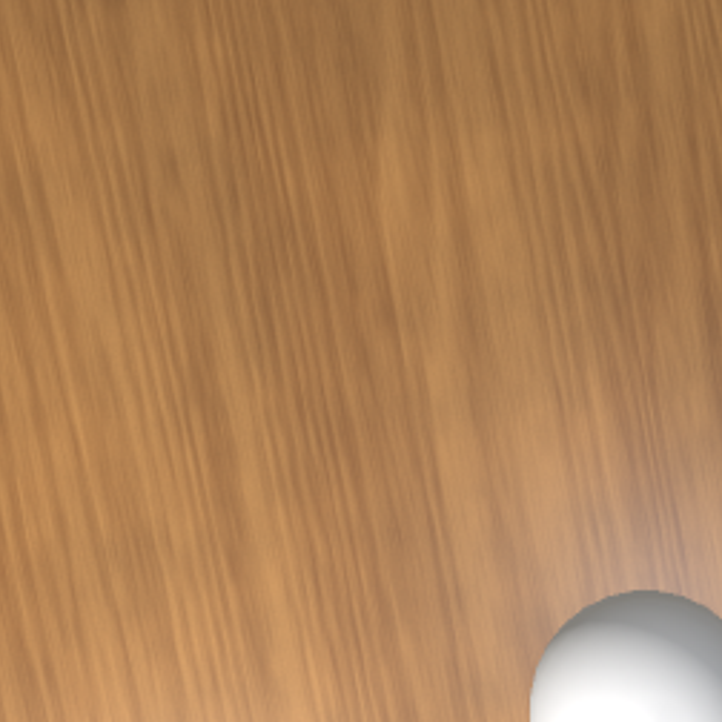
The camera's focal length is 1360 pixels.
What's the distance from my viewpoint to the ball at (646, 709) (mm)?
342 millimetres

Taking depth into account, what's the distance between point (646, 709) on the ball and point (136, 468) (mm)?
179 millimetres

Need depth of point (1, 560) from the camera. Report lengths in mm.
438 millimetres

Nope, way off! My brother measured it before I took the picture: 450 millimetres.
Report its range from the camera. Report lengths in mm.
450 millimetres

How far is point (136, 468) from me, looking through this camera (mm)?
445 millimetres

